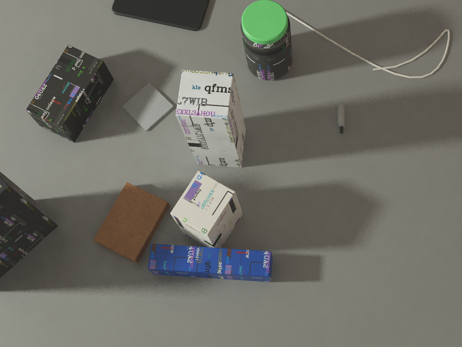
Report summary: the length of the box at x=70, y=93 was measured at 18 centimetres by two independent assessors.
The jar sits 155 centimetres from the camera.
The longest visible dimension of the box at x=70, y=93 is 18 centimetres.
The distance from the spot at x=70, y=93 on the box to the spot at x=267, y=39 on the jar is 42 centimetres.
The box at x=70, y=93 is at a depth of 163 centimetres.
